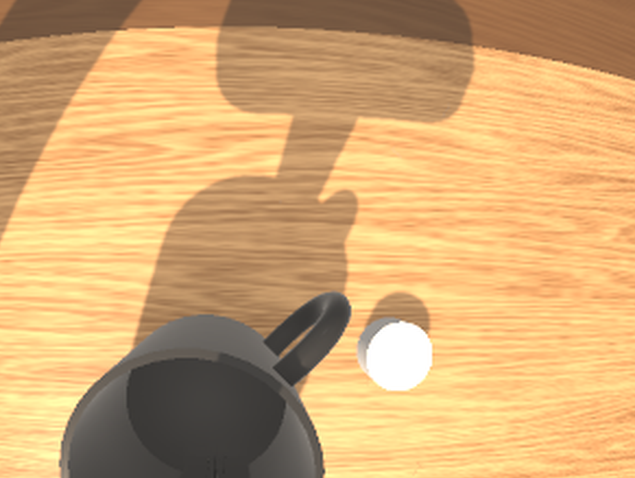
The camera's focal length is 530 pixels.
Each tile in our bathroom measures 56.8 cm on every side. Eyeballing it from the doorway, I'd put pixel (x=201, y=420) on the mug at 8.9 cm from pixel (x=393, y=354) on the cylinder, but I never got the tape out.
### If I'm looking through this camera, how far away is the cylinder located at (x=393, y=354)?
~24.3 cm

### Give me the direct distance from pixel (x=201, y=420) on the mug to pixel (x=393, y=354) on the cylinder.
~9.9 cm

